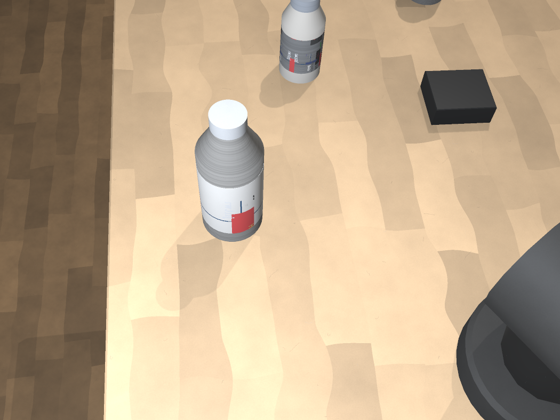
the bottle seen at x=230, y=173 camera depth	50.5cm
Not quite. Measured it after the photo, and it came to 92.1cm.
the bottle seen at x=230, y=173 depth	92.1cm
